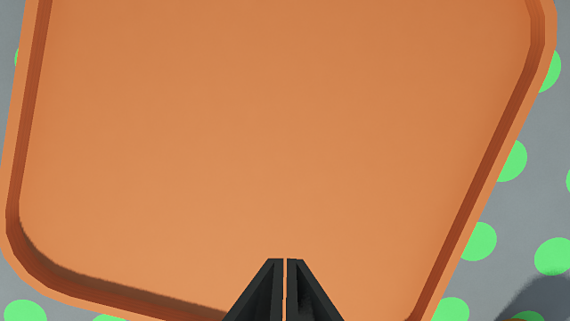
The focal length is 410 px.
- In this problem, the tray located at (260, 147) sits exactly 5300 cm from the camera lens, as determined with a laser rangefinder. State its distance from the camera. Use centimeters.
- About 20.1 cm, going by the photo. Is 5300 cm a typo?
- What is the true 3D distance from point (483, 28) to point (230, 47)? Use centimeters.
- 11.6 cm
